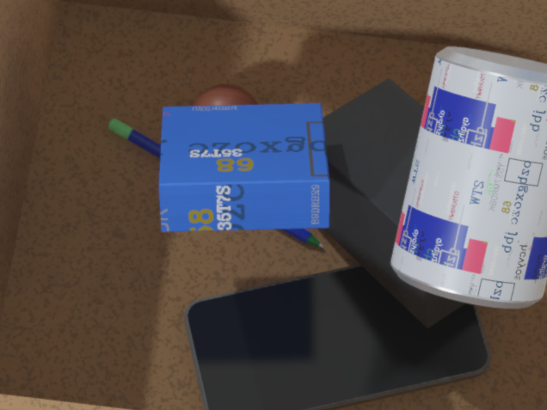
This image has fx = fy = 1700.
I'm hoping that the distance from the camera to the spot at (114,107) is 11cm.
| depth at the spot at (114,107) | 98.2cm |
